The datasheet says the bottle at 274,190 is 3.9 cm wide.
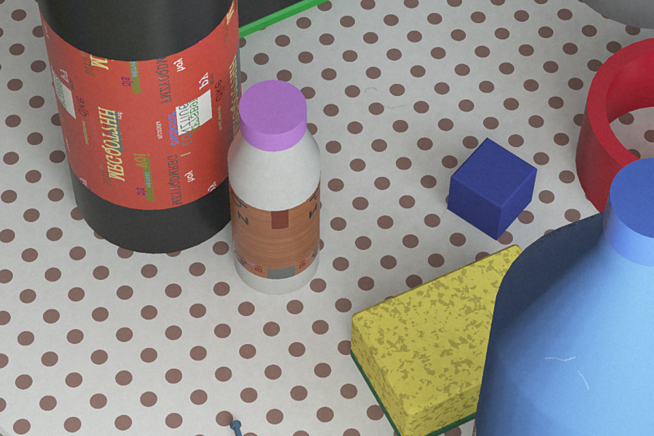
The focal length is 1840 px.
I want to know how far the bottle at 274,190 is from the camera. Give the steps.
True size: about 3.9 cm (as stated)
Edge pixels: (229, 187), (319, 187)
Size in the image = 319 - 229 = 90 px
Depth = focal length * true size / size in the image = 1840 * 3.9 / 90 = 79.7 cm
